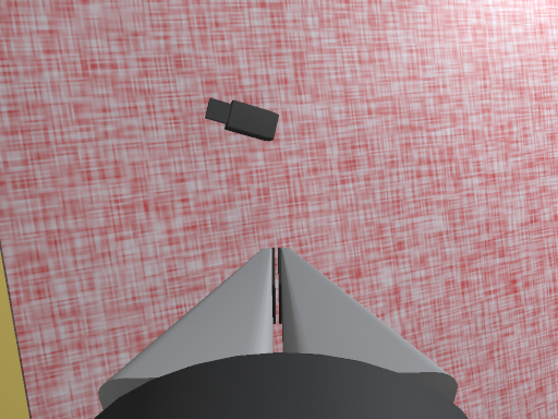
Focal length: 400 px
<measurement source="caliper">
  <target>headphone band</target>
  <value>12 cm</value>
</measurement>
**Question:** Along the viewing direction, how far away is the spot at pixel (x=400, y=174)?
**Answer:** 37.5 cm

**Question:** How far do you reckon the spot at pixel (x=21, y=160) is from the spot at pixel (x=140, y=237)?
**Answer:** 9.8 cm

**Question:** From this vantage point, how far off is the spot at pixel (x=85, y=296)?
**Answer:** 30.2 cm

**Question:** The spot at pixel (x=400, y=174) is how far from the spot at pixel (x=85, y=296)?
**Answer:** 28.5 cm

